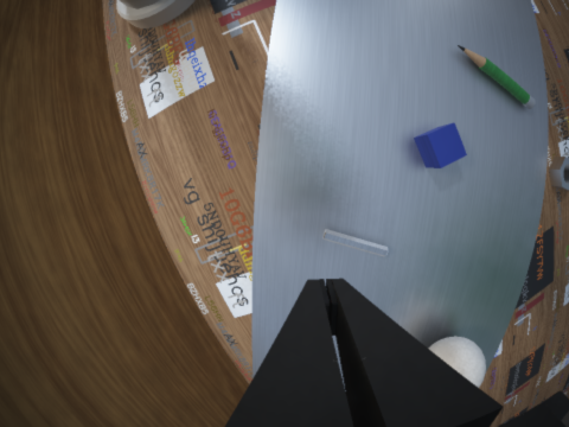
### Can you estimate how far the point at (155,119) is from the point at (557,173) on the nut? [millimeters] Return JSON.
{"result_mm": 382}

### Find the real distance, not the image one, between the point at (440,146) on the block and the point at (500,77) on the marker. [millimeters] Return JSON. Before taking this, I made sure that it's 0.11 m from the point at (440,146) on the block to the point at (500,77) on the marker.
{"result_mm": 110}

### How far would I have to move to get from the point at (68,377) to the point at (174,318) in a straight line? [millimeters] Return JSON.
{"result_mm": 335}

